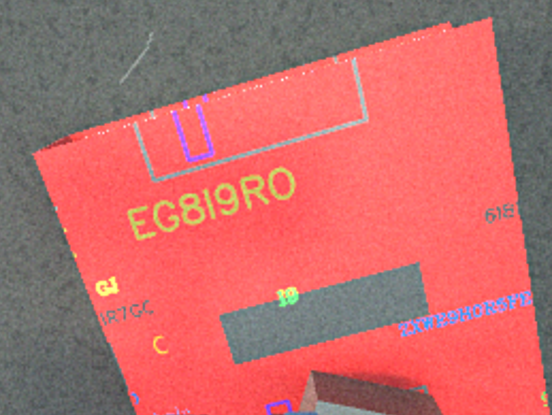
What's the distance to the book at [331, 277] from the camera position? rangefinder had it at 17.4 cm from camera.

17.4 cm

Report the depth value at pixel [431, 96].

16.3 cm

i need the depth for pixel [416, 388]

18.4 cm

